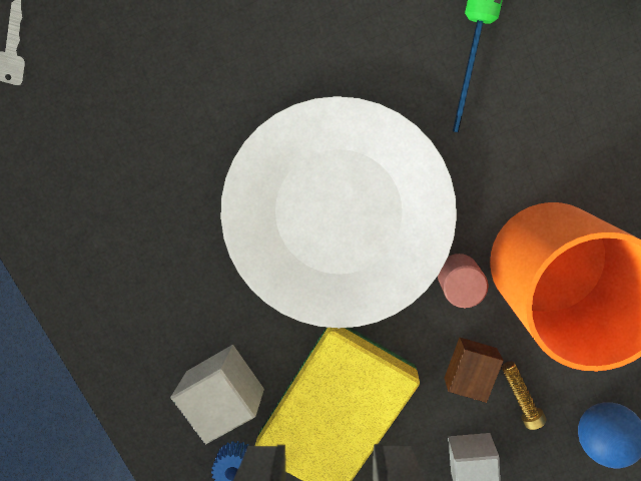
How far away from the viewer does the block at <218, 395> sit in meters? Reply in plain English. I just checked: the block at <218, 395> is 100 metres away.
It looks closer to 0.381 metres, so I'd double-check that 100 metres.
